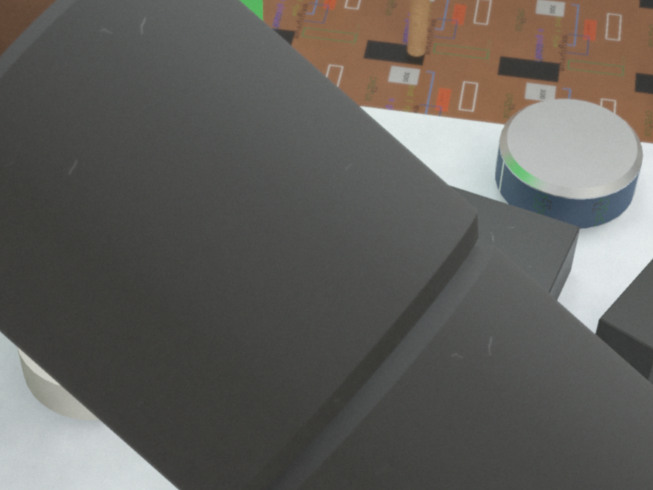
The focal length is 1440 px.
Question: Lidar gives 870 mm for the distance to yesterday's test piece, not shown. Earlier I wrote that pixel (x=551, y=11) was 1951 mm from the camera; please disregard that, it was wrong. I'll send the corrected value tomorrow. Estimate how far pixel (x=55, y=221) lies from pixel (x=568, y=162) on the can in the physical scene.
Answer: 648 mm

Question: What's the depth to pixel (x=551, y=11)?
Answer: 2266 mm

